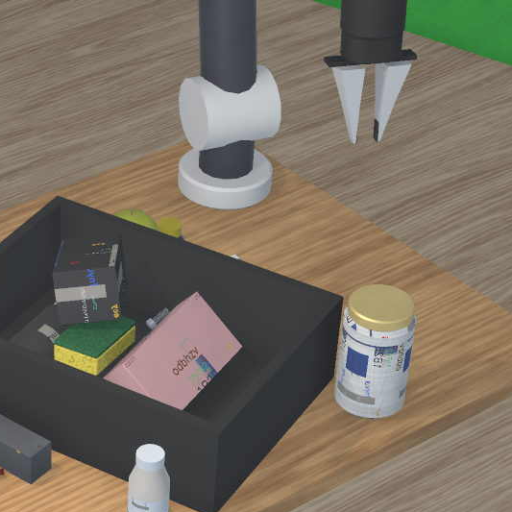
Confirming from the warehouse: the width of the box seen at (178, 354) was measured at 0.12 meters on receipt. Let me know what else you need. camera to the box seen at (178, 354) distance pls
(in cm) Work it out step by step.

Real span ≈ 12.0 cm (from the question)
Endpoints: (148, 333), (202, 388)
Apparent span = √((202 − 148)² + (388 − 333)²) = 77 px
Focal length ≈ 1820 px
Distance from the camera = focal length × real span ÷ apparent span = 1820 × 12.0 ÷ 77 = 283.6 cm
